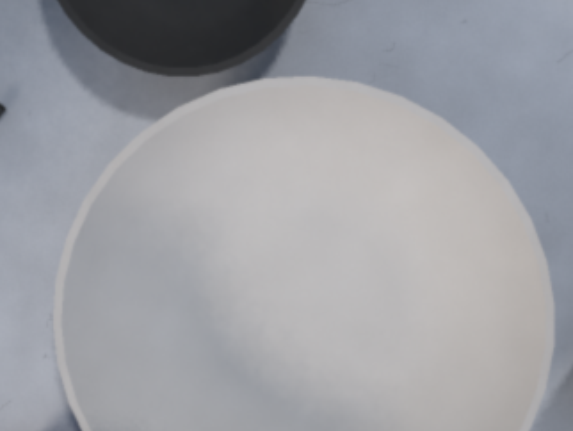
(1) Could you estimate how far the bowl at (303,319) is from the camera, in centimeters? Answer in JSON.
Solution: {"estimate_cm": 25.1}
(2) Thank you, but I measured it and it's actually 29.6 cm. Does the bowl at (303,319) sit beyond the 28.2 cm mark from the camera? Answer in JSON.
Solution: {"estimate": true}
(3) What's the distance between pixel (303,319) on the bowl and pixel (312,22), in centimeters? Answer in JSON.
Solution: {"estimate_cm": 13.7}
